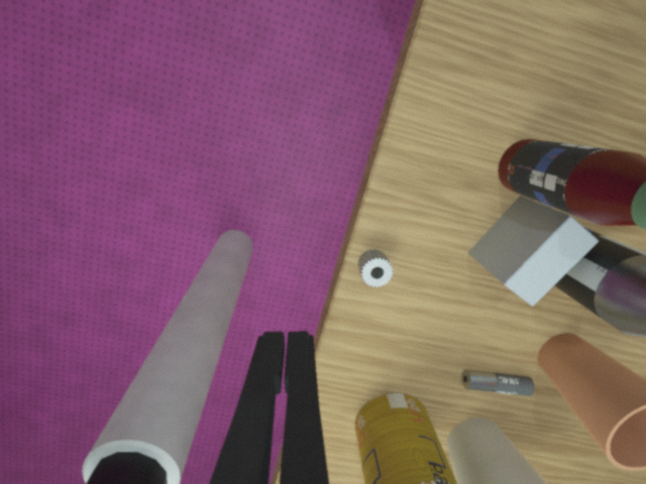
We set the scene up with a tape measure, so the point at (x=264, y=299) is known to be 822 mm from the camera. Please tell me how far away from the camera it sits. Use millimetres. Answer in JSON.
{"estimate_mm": 822}
